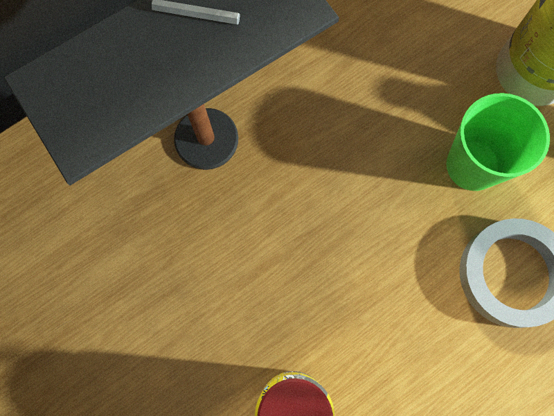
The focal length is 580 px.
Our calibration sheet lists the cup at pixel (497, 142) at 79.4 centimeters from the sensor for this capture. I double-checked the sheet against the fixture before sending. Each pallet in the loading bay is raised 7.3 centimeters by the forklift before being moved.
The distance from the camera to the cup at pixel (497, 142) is 79.4 centimeters.
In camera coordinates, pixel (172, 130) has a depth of 83.2 centimeters.
